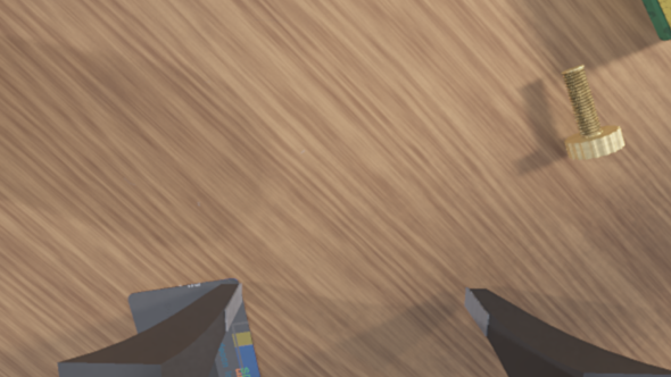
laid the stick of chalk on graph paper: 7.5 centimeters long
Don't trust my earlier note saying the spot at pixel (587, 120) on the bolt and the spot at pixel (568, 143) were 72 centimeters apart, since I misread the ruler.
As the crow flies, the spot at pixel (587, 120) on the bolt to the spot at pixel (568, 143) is 1 centimeter.
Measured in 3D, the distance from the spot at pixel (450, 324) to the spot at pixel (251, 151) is 12 centimeters.
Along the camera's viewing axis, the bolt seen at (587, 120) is 15 centimeters out.
